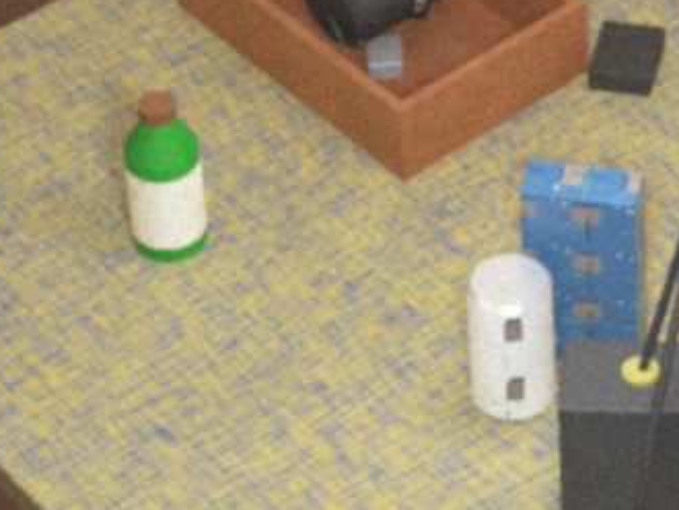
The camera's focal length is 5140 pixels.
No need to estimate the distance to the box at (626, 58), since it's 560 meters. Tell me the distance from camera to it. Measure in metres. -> Roughly 4.25 meters. The 560 meters figure must have the wrong number or unit.
